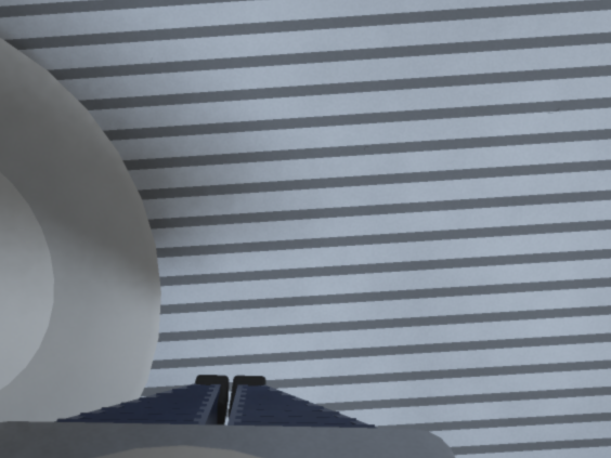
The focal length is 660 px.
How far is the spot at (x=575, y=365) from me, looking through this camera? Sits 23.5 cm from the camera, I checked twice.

23.5 cm

